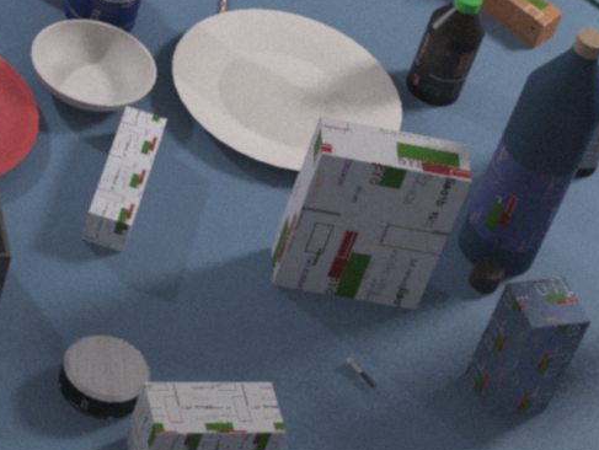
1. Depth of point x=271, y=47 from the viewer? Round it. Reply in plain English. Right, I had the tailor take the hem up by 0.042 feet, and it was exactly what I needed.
Close to 9 feet.
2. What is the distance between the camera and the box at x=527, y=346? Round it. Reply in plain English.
Approximately 8 feet.
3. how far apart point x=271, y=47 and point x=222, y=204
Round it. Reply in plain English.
Around 1 foot, point to point.
